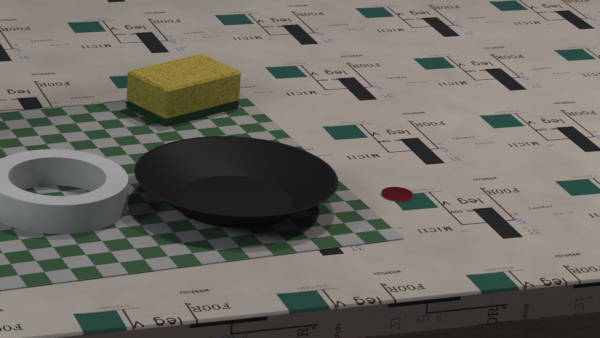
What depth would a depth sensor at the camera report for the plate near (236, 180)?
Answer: about 1.69 meters
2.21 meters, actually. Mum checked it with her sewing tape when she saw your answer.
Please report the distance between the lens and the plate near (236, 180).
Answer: 2.21 meters
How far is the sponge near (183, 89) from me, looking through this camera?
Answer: about 2.35 meters
